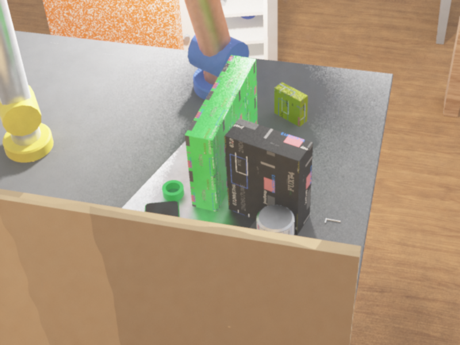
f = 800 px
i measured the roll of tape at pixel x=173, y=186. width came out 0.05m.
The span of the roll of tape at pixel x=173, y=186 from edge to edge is 0.05m.
